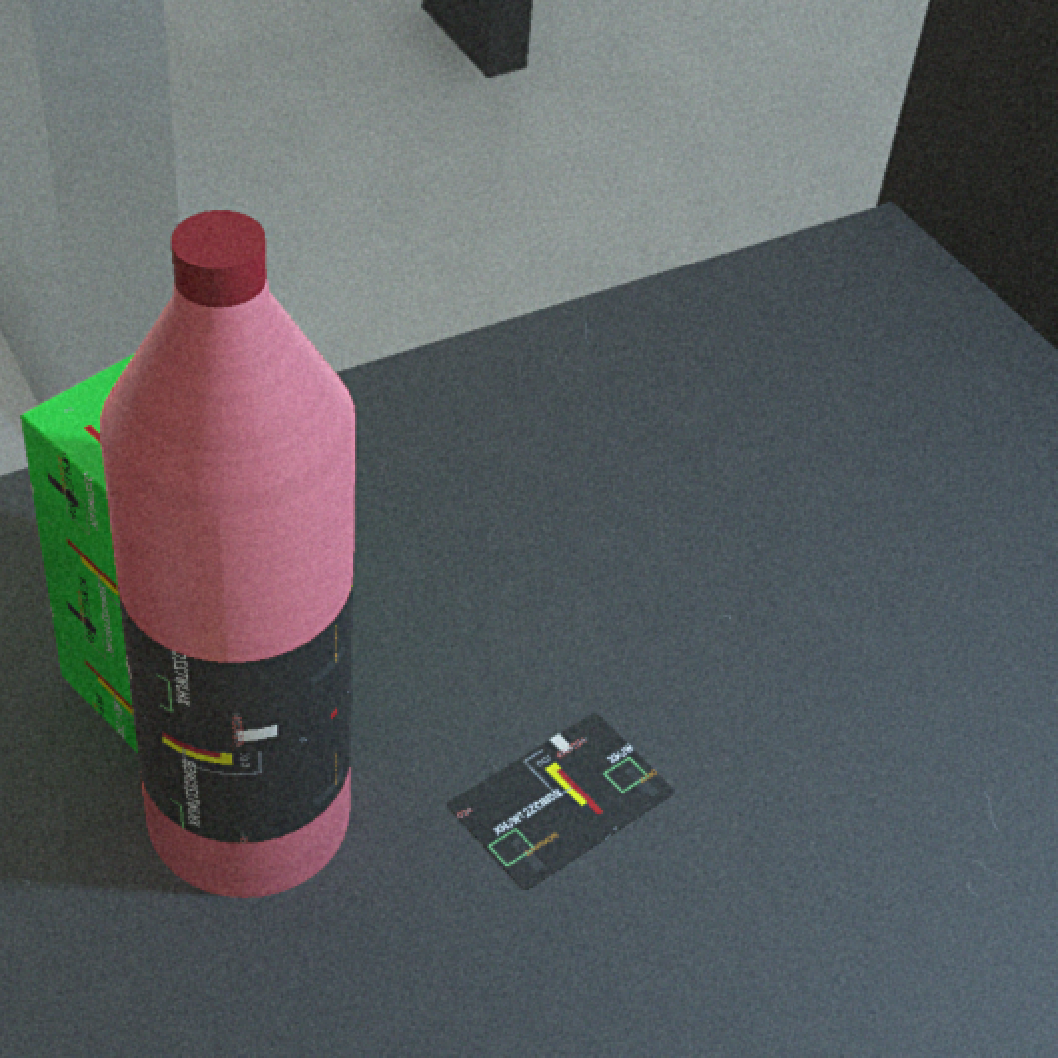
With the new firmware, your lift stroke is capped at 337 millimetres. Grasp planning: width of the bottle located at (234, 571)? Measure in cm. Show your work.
Depth ≈ 65.6 cm
Edges: (114, 553), (352, 553)
Size in the image = 352 - 114 = 238 px
Focal length ≈ 1860 px
Actual size = depth · size in the image / focal length = 65.6 · 238 / 1860 = 8.4 cm
